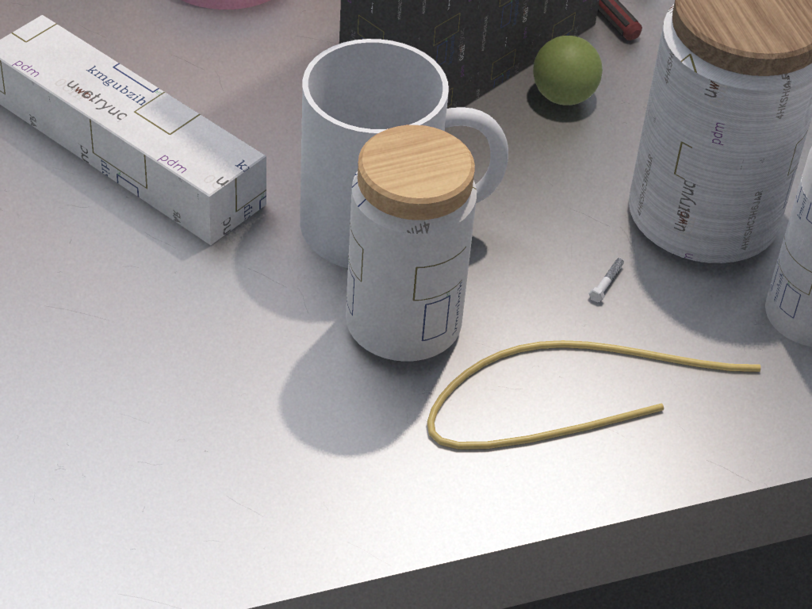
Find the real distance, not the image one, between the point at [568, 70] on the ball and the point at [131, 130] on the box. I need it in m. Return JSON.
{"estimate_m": 0.267}
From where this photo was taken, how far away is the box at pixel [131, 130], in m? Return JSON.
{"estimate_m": 1.036}
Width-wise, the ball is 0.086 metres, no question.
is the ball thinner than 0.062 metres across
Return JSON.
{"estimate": false}
